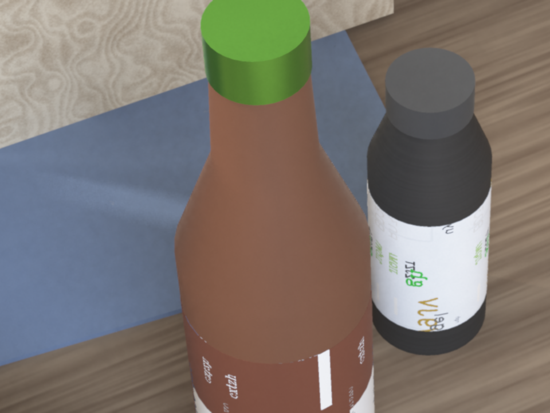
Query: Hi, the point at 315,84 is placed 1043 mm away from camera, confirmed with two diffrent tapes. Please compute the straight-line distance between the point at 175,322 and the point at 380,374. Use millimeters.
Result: around 96 mm
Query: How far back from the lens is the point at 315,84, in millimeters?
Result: 1043 mm
